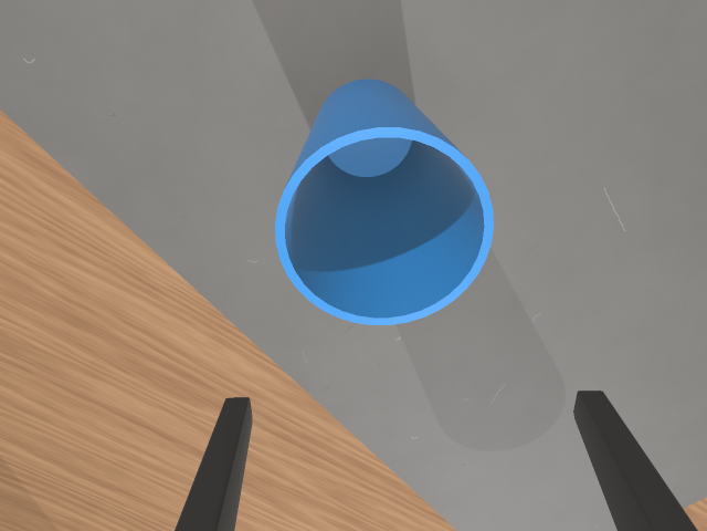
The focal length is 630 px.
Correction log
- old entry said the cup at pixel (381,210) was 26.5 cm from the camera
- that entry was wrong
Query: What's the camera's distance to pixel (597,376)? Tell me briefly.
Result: The z-distance from the camera to pixel (597,376) is 36.6 cm.
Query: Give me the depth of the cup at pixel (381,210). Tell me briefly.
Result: The cup at pixel (381,210) is at a depth of 27.1 cm.
